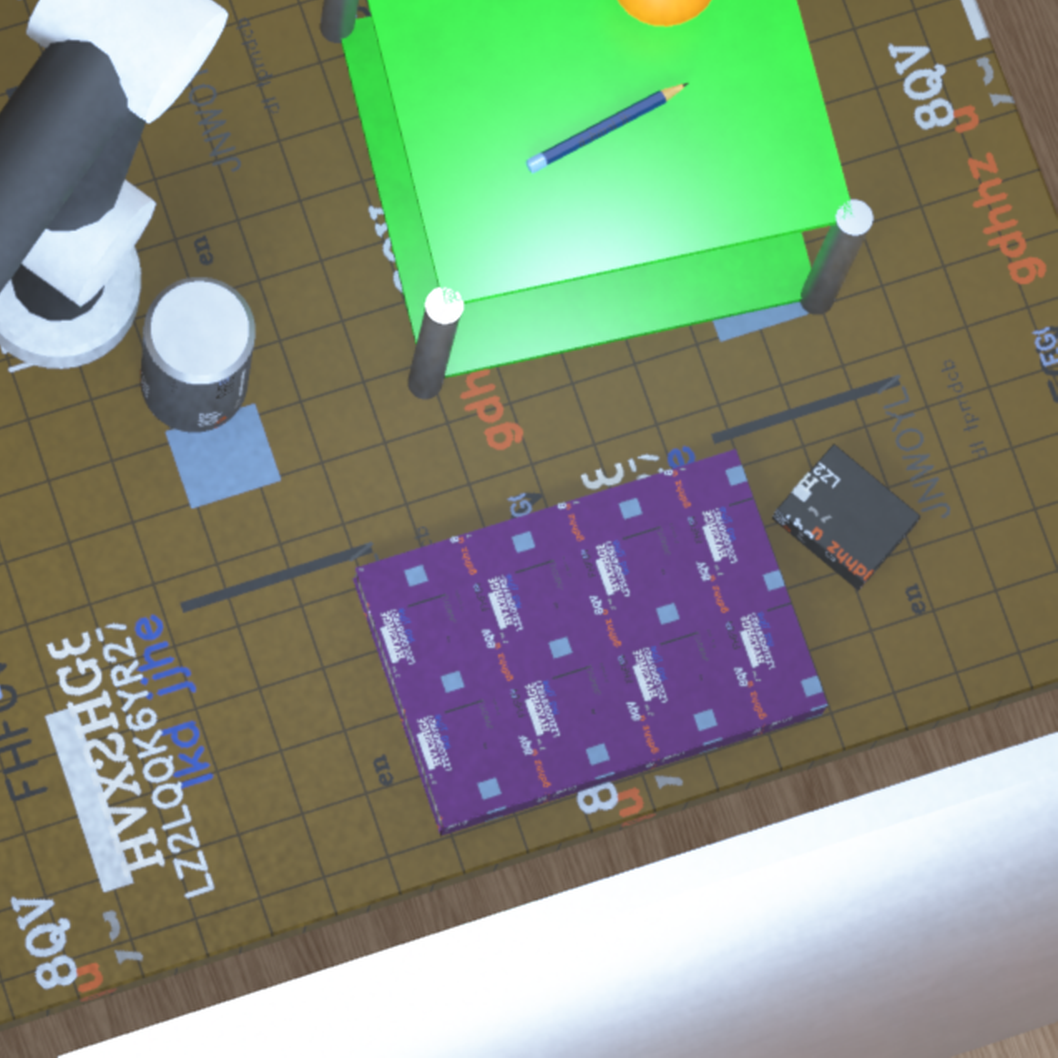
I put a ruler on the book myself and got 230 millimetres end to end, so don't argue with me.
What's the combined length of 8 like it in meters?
1.84 m.

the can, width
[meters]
0.06 m.

